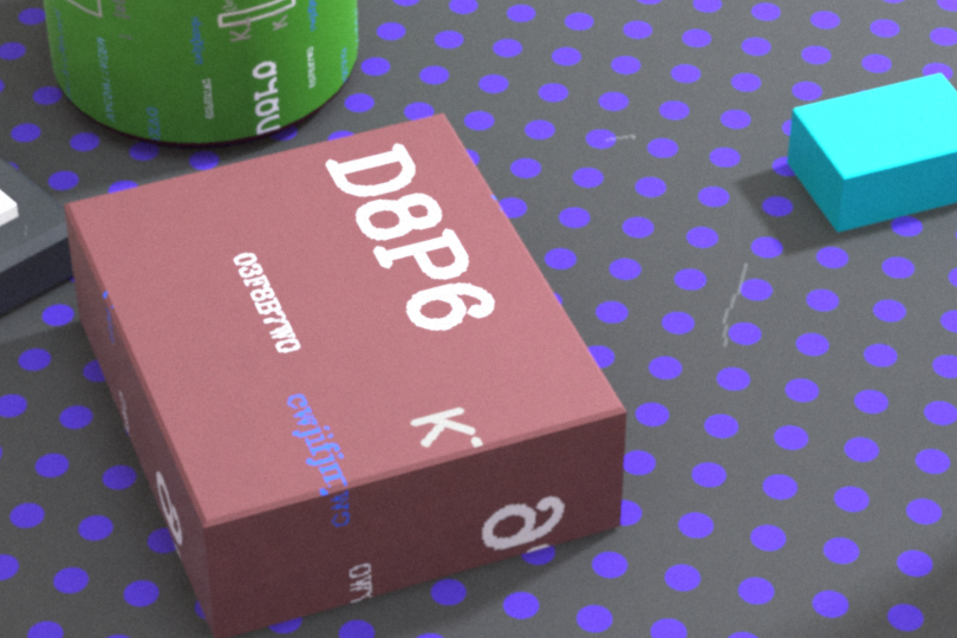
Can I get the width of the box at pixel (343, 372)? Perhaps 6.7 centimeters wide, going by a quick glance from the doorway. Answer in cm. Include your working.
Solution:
Depth ≈ 49.3 cm
Edge pixels: (125, 426), (559, 303)
Size in the image = √((559 - 125)² + (426 - 303)²) = 451 px
Focal length ≈ 2710 px
Physical size = depth × size in the image / focal length = 49.3 × 451 / 2710 = 8.2 cm
